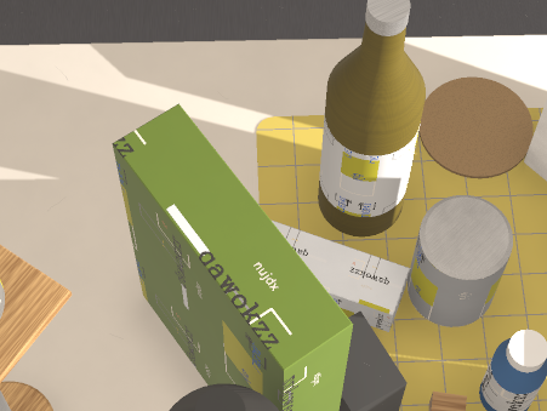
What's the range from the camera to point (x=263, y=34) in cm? Approximately 238.4 centimeters.
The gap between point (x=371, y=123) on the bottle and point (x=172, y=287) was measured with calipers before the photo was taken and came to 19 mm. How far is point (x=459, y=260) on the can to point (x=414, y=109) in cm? Approximately 12.7 centimeters.
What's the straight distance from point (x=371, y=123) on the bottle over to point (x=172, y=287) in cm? 19 mm can't be right. It looks like about 19.4 centimeters.
